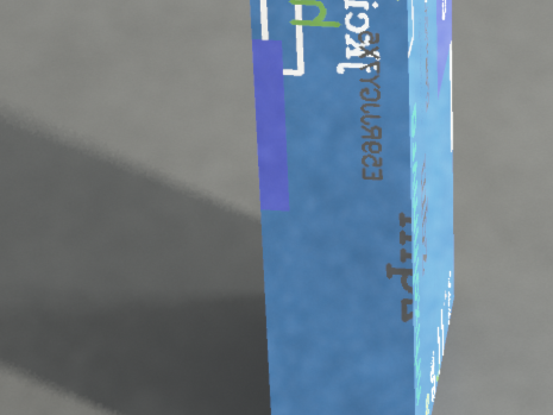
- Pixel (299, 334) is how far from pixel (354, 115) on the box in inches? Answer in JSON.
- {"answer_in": 2.8}
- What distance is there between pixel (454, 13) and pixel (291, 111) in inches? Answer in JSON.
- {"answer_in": 11.2}
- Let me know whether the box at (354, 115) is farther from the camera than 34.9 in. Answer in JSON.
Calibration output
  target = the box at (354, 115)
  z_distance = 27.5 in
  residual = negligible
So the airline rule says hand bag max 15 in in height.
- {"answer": false}
